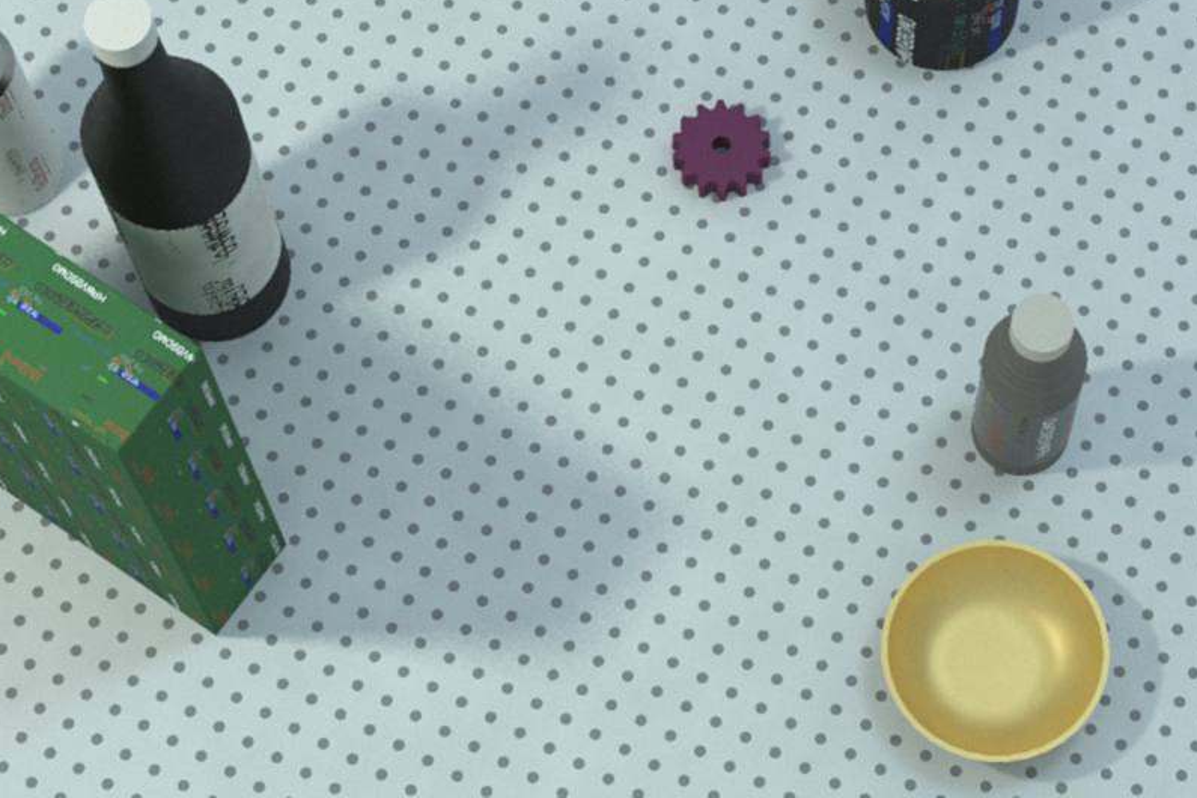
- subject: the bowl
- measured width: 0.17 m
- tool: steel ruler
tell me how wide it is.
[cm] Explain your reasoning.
True size ~ 17.0 cm (from the question)
No estimate is needed, so the answer is 17.0 cm.
